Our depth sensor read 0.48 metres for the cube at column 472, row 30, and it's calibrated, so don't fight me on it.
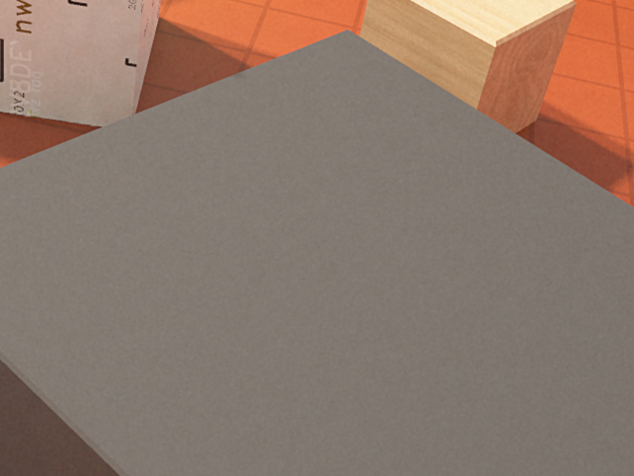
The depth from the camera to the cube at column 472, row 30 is 0.48 metres.
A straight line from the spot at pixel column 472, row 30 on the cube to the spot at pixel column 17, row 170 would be 0.2 metres long.
